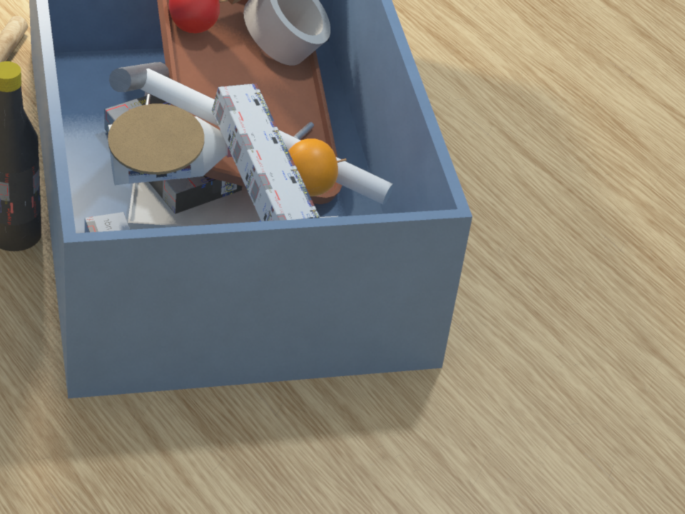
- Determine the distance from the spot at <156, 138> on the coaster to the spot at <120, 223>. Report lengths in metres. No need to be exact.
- 0.1 m
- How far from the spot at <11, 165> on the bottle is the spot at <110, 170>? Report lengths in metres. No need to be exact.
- 0.2 m
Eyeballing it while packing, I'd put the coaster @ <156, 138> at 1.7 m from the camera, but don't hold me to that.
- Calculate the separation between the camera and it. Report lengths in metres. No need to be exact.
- 1.8 m
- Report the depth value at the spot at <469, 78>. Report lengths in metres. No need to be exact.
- 2.2 m
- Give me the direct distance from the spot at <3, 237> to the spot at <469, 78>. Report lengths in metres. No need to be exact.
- 0.7 m
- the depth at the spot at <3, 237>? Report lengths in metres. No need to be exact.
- 1.9 m
